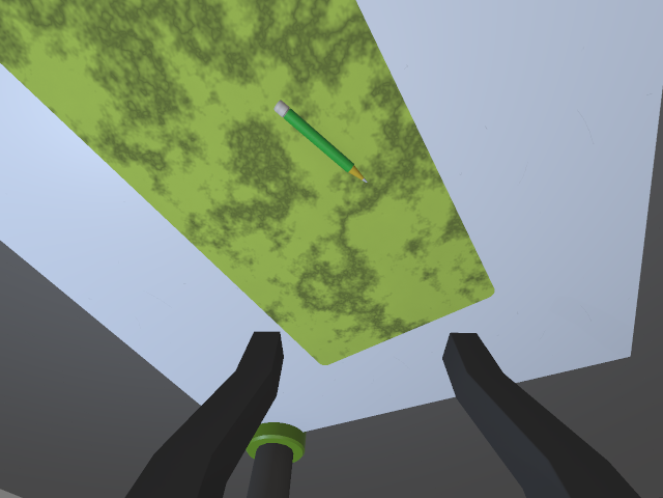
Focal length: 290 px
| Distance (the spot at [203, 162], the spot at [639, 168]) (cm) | 34.4 |
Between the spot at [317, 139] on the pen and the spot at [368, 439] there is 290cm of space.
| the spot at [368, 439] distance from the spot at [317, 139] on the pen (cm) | 290 |
